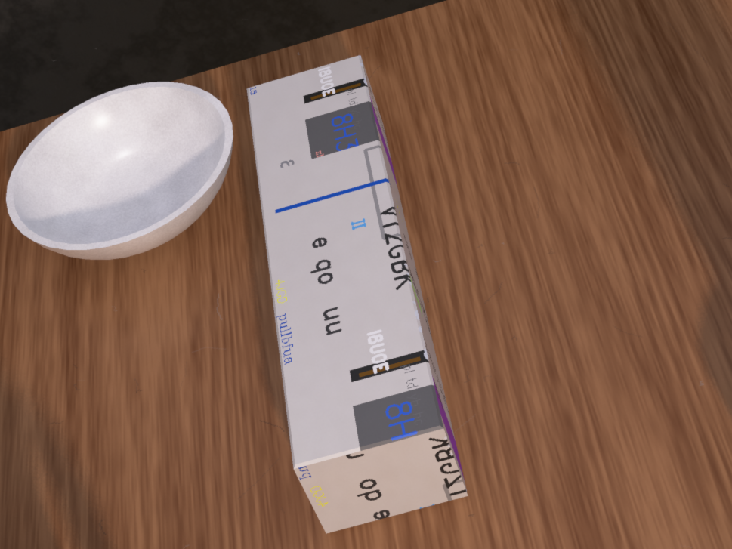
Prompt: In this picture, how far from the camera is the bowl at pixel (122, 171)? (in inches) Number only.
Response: 22.5

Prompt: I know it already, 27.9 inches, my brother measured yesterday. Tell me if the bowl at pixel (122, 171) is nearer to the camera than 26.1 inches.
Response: No

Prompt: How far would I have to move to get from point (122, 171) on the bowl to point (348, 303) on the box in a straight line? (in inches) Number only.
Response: 8

